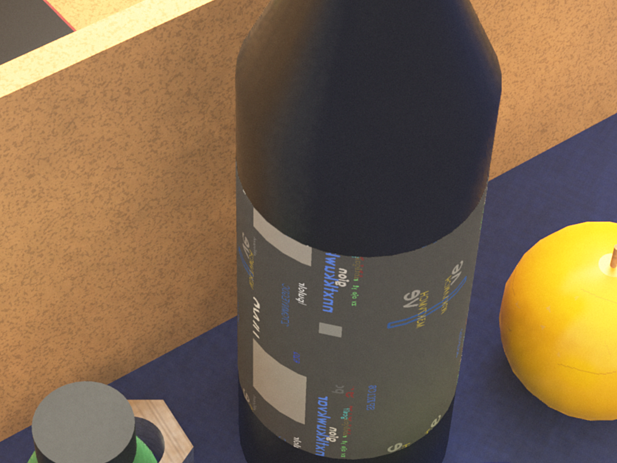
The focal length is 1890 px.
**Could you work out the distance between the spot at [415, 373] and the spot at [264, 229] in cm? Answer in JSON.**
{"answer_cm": 7.9}

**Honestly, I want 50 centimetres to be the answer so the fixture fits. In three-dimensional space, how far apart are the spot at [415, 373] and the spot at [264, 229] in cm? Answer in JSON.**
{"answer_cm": 7.9}

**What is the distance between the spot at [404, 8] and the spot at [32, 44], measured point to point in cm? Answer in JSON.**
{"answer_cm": 32.3}

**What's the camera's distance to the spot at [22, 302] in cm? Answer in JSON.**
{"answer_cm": 62.6}

